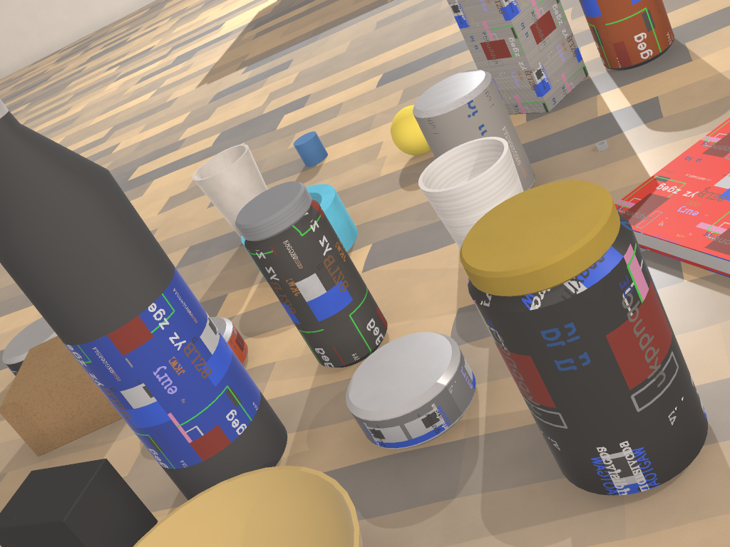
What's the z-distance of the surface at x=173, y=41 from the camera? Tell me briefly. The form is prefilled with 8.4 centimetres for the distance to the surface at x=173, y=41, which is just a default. Depth: 246.8 centimetres.
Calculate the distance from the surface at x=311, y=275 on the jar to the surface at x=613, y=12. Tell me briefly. About 44.1 centimetres, straight-line.
